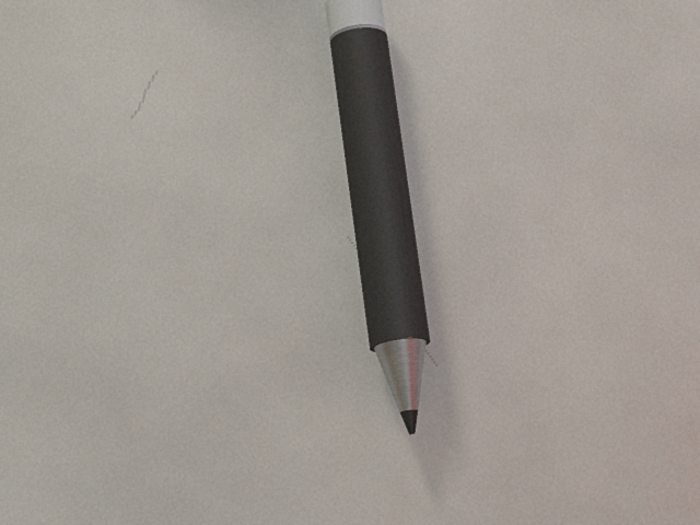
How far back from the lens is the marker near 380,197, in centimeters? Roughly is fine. Somewhere near 41cm.
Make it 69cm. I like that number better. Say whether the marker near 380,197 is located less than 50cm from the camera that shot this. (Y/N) Y.
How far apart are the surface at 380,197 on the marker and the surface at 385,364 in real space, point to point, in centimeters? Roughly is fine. About 4cm, straight-line.
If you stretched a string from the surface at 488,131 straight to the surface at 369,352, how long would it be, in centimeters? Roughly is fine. Estimated: 7cm.
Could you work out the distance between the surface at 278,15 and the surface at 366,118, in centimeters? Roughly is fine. Estimated: 4cm.
